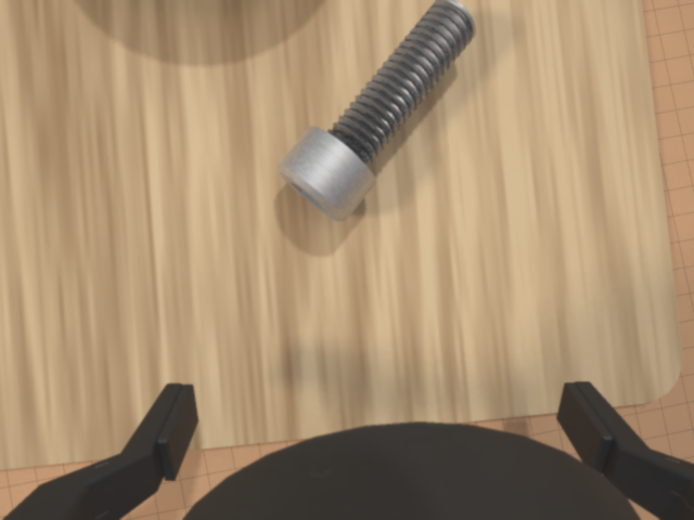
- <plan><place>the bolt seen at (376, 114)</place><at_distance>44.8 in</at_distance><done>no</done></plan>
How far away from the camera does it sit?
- 5.1 in
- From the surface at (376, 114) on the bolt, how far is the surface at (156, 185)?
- 2.8 in
